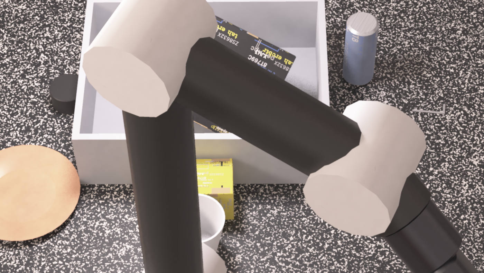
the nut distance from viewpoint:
2.13 meters
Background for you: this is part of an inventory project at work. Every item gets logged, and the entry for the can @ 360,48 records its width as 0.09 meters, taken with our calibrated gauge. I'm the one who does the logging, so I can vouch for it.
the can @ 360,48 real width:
0.09 meters
